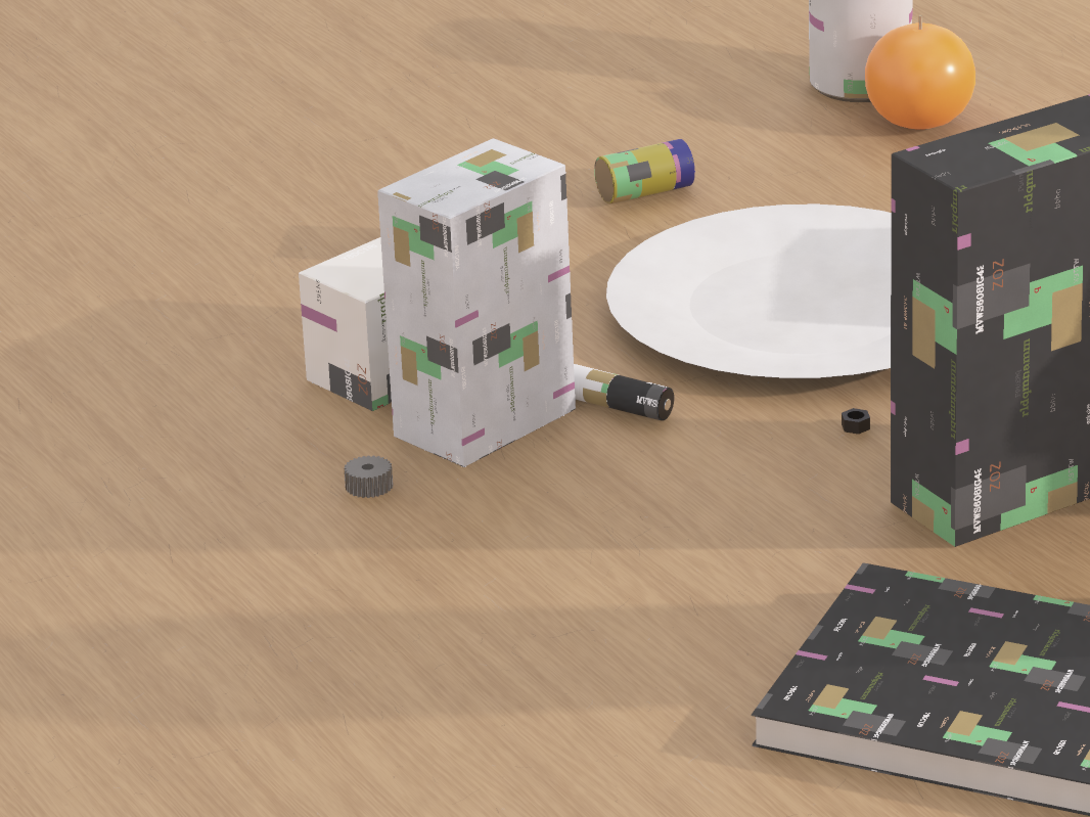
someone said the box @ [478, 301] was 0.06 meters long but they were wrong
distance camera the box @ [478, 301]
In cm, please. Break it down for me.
Actual span ≈ 18.3 cm
Endpoints: (469, 149), (489, 453)
Span in the image = √((489 - 469)² + (453 - 149)²) = 305 px
Focal length ≈ 3980 px
Depth = focal length × actual span / span in the image = 3980 × 18.3 / 305 = 238.8 cm
